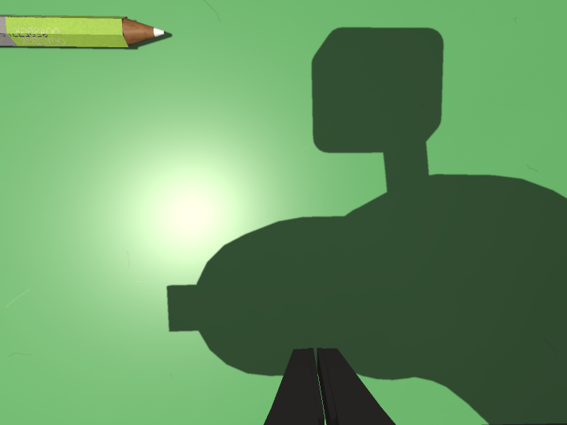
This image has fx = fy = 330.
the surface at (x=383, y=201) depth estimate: 5 inches
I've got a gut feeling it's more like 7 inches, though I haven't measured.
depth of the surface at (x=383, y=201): 5 inches
